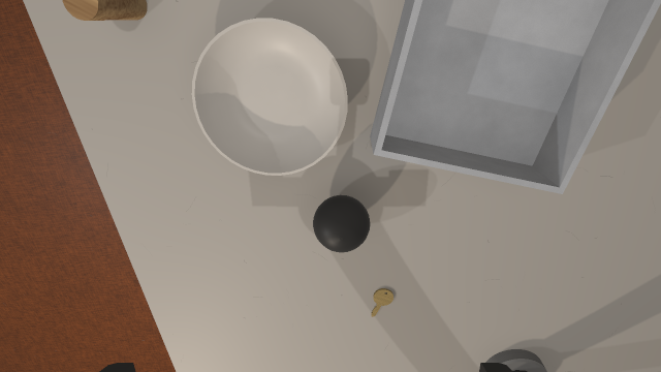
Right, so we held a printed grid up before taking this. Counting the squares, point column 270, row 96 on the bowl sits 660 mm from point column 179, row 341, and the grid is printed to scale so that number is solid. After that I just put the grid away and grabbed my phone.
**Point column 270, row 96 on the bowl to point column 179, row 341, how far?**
660 mm

